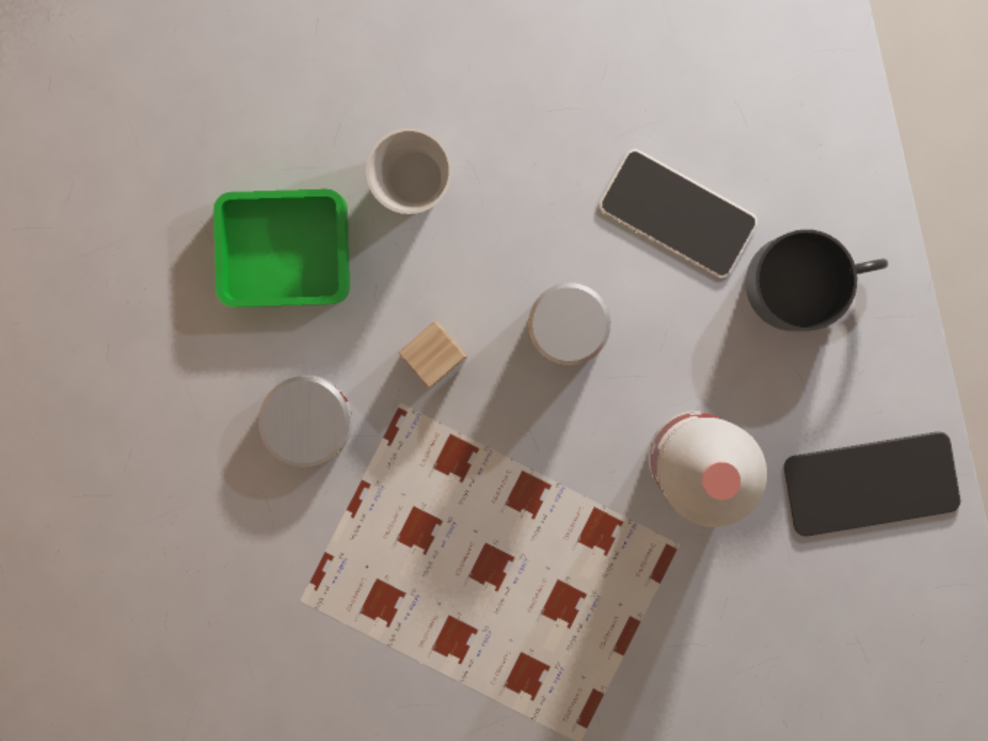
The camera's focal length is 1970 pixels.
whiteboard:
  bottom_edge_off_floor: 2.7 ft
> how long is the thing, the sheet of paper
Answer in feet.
1 ft
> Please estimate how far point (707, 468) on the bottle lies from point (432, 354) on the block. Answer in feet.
1.2 ft
